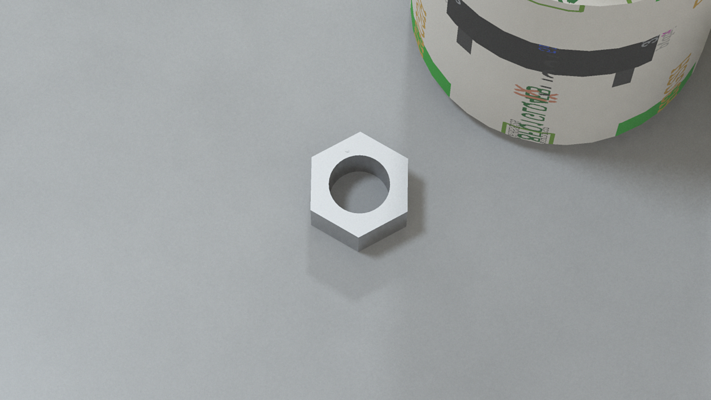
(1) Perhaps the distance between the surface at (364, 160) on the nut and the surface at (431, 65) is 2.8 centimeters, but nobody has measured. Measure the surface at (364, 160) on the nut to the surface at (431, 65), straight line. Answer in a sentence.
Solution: Measured point to point, the surface at (364, 160) on the nut and the surface at (431, 65) are 3.2 centimeters apart.
